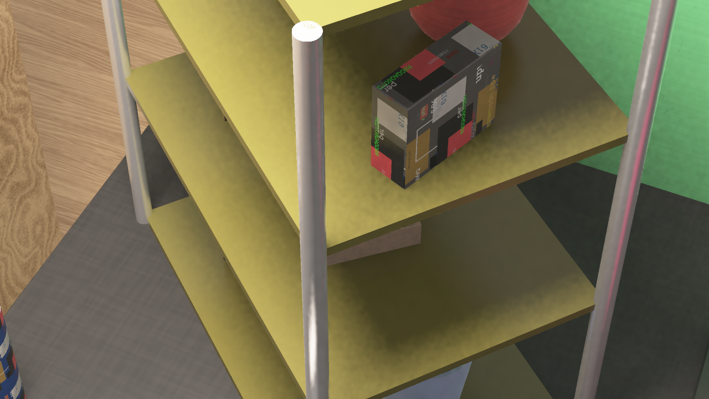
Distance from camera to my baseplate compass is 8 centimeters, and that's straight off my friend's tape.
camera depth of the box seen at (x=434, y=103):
91 centimeters.
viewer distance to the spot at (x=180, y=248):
138 centimeters.
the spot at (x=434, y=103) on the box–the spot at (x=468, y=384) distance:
43 centimeters.
